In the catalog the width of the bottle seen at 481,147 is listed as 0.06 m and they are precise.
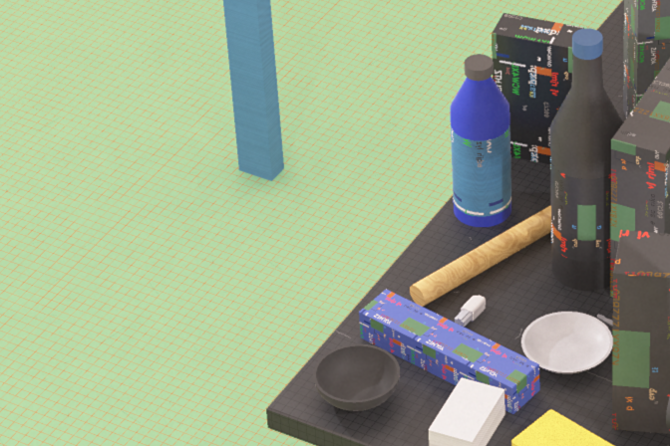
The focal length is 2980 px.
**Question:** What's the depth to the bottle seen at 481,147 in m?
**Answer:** 3.03 m

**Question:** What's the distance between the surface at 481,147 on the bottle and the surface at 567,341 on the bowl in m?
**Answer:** 0.23 m

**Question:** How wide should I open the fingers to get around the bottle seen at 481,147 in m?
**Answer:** 0.06 m

